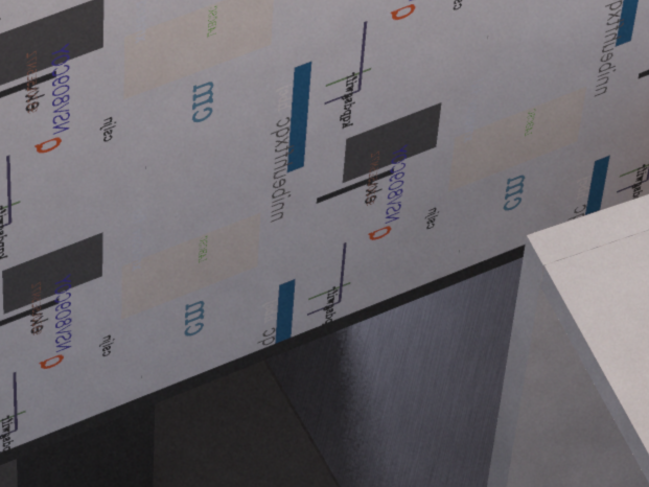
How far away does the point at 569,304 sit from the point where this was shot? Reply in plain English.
Depth: 1.56 meters.

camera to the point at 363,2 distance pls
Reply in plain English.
The camera is 1.54 meters from the point at 363,2.

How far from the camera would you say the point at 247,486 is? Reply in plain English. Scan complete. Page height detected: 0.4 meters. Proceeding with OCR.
Roughly 1.81 meters.

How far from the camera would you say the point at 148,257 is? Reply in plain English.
Approximately 1.61 meters.

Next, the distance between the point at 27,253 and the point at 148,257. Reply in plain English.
Approximately 0.06 meters.

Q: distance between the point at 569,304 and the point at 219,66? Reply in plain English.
Roughly 0.17 meters.

